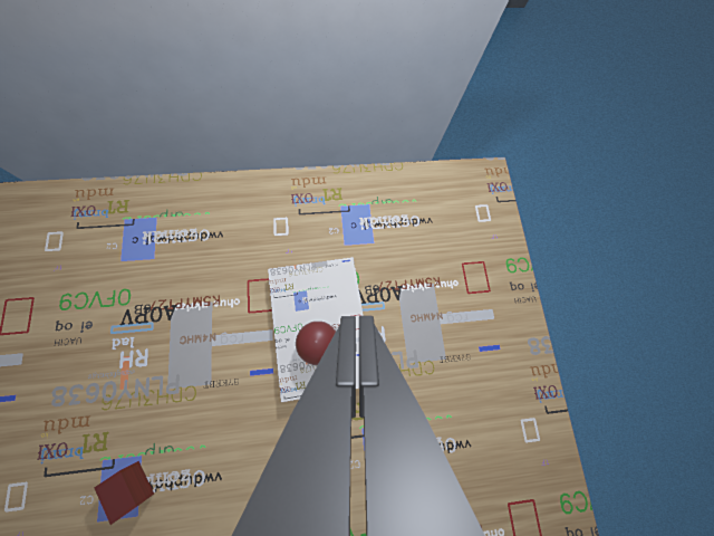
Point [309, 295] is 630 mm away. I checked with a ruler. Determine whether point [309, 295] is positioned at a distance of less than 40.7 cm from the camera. nope
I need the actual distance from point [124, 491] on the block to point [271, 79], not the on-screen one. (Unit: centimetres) 93.2
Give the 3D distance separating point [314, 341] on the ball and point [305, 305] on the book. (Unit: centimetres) 10.4
